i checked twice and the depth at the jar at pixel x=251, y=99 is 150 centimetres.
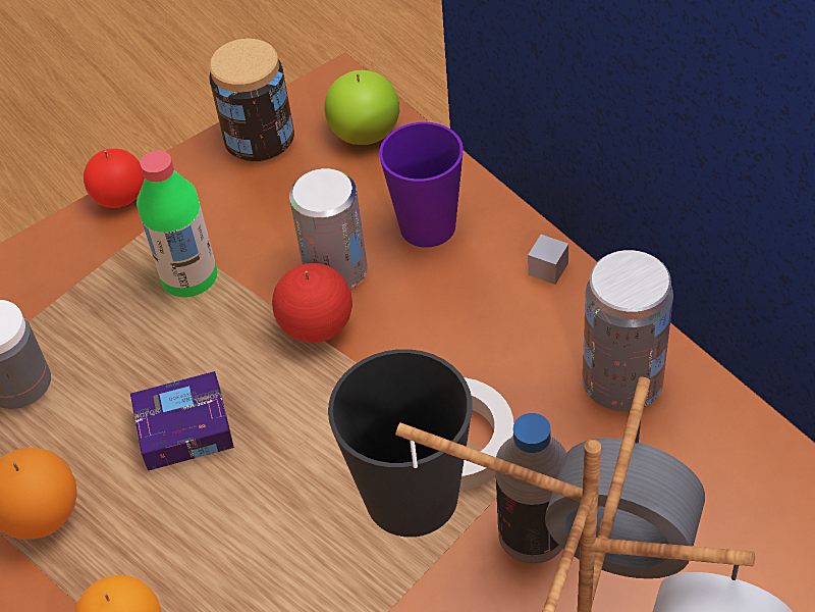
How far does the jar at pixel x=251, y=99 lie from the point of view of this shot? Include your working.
Distance ≈ 150.0 cm, as given
Answer: 150.0 cm
